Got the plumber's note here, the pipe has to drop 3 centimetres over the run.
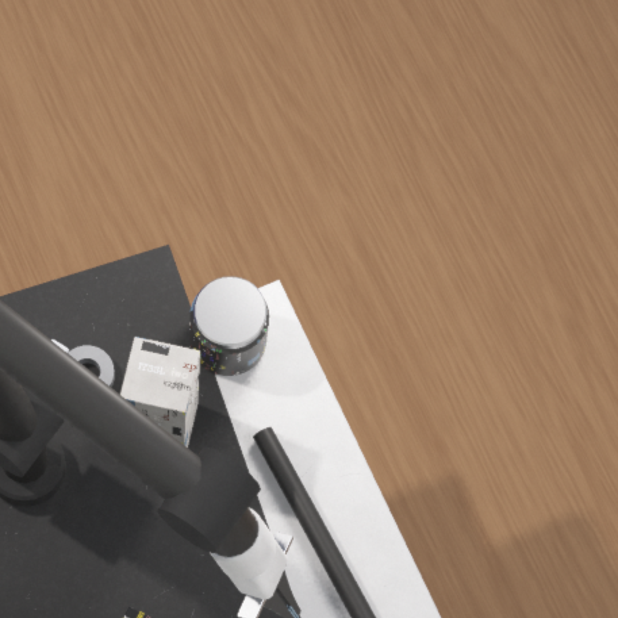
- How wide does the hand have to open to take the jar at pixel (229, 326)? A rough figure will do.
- About 9 centimetres
